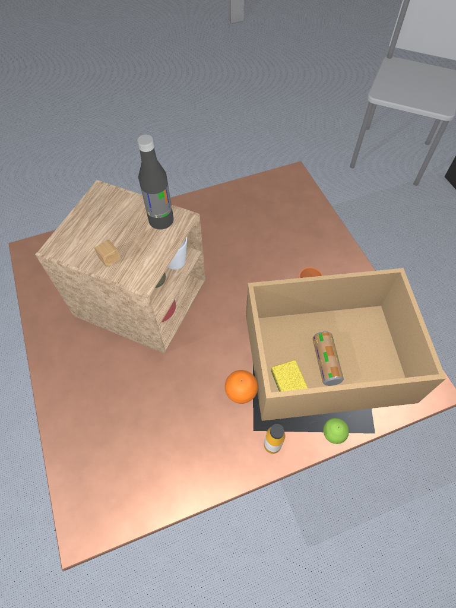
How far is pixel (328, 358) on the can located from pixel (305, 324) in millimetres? 143 mm
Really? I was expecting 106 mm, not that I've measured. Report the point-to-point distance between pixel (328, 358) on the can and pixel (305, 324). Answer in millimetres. 143 mm
